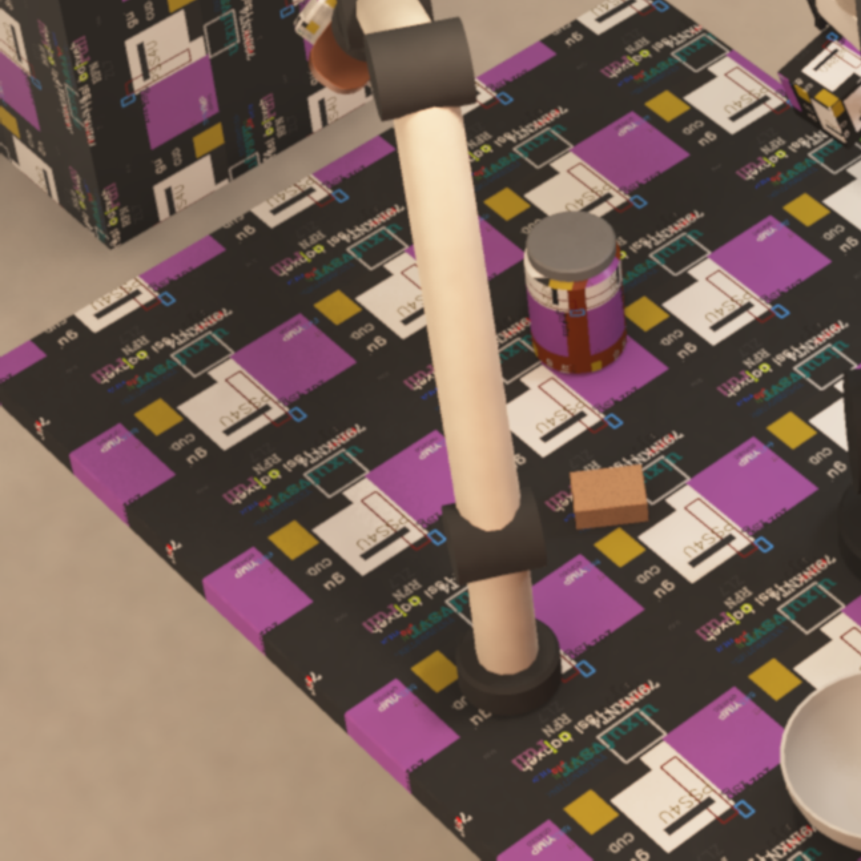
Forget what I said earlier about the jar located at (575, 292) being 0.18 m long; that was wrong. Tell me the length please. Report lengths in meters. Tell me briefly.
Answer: 0.15 m end to end.
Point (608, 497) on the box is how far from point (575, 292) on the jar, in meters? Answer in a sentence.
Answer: I'd say 0.19 m.
